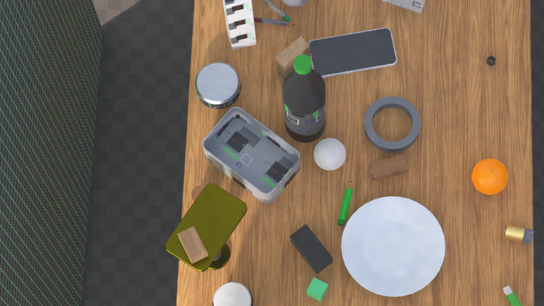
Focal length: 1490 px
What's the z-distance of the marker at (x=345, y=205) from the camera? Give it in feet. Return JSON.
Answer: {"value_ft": 9}
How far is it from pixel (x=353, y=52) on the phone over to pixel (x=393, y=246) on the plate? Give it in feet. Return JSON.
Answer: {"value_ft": 1.3}
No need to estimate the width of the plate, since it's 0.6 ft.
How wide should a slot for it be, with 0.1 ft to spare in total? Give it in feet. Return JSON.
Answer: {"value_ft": 0.7}
